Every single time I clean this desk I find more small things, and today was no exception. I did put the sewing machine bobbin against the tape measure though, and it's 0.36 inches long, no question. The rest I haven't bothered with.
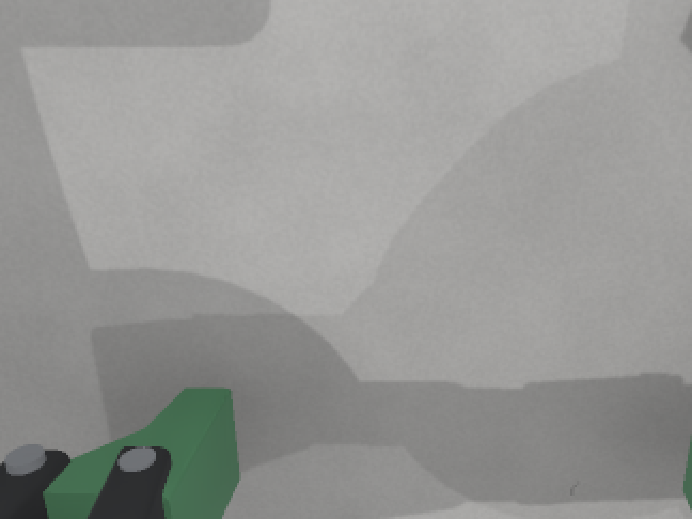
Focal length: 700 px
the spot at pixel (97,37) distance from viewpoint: 4 inches.
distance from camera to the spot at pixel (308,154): 4 inches.
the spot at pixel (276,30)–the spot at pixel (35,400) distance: 3 inches.
